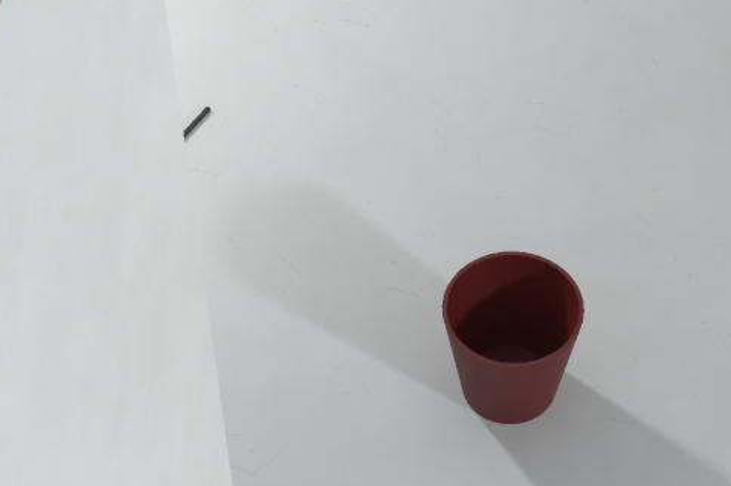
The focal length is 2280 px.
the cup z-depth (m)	1.54
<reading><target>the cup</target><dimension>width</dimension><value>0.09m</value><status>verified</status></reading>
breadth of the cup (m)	0.09
